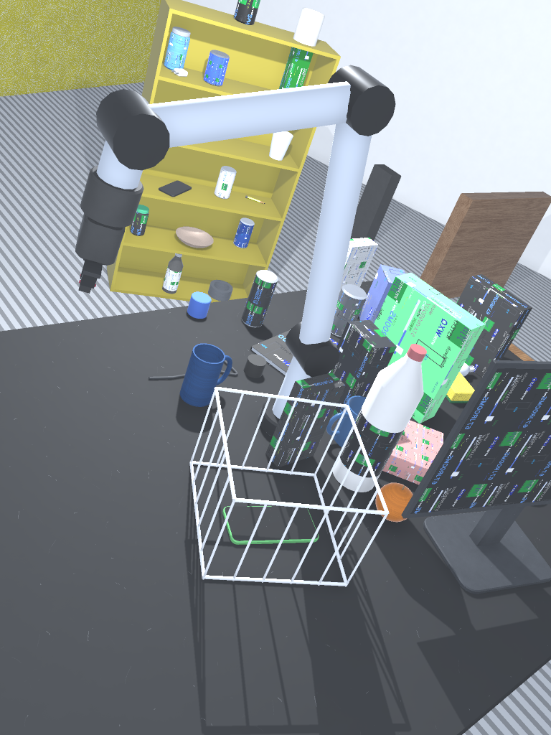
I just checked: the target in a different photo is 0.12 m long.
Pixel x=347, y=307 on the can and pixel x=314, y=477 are 0.55 m apart.
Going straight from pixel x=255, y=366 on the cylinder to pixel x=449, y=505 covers 0.54 m.
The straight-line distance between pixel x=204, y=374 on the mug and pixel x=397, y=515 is 0.45 m.
